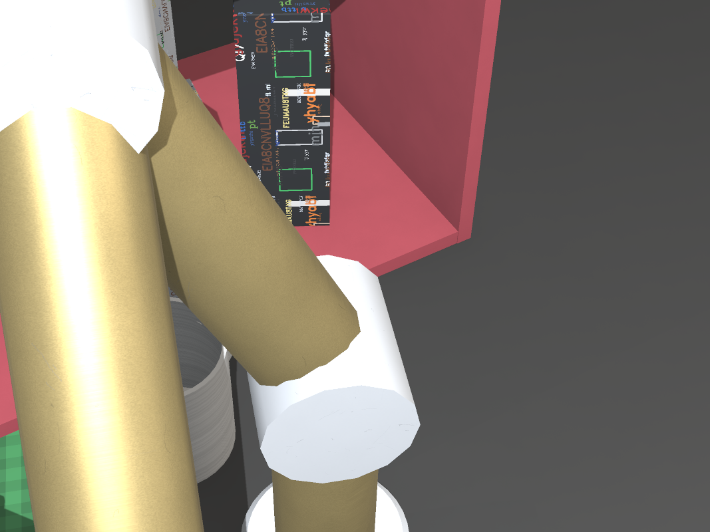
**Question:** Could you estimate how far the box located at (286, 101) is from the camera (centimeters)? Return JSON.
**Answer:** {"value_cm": 80}

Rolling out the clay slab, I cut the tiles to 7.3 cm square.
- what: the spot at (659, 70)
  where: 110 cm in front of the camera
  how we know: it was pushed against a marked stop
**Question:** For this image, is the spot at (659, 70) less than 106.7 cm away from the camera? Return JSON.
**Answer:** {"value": false}

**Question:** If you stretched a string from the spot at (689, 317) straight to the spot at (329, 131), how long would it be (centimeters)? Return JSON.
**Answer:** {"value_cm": 30.7}

